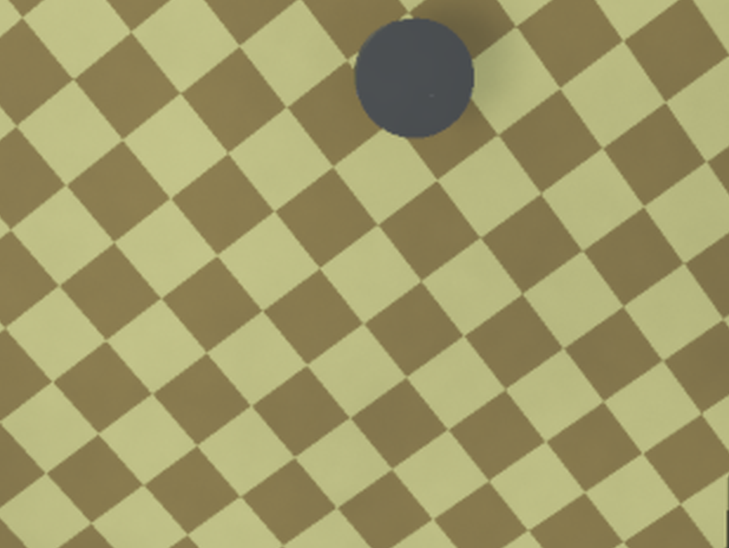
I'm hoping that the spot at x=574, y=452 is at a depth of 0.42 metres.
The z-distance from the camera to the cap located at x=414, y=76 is 0.22 metres.
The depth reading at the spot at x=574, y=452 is 0.27 metres.
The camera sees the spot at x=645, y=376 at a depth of 0.26 metres.
